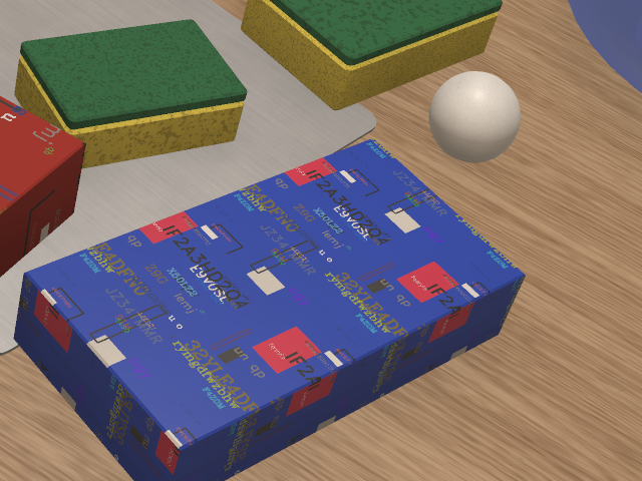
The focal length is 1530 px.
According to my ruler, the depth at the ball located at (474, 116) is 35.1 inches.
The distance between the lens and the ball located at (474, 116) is 35.1 inches.
